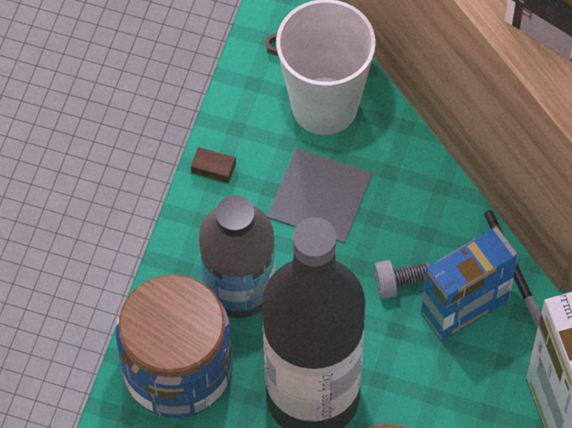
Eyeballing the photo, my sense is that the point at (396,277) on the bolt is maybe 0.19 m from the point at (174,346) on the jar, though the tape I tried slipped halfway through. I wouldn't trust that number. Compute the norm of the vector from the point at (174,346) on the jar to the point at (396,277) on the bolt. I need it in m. 0.21
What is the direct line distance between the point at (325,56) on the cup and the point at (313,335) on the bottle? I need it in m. 0.37
